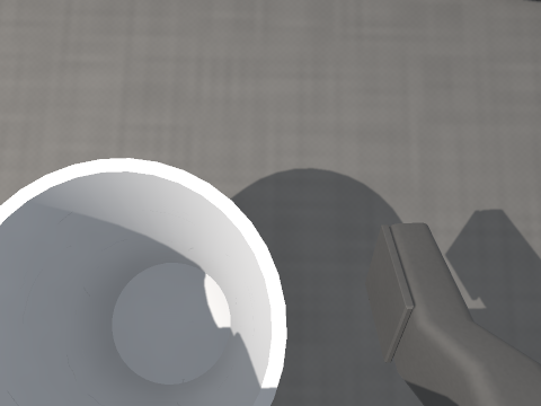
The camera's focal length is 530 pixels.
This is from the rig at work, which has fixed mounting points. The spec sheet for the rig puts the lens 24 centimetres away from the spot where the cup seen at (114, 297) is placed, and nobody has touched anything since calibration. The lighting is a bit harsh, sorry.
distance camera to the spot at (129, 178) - 14.8 centimetres
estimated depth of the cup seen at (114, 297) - 24 centimetres
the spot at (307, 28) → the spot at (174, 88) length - 7.8 centimetres
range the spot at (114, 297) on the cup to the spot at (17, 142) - 9.6 centimetres
